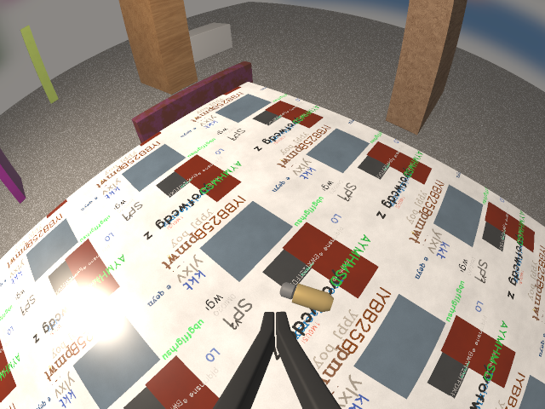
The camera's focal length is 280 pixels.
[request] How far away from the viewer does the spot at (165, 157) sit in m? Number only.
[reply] 0.406
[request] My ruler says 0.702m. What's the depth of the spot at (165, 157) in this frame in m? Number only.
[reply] 0.702
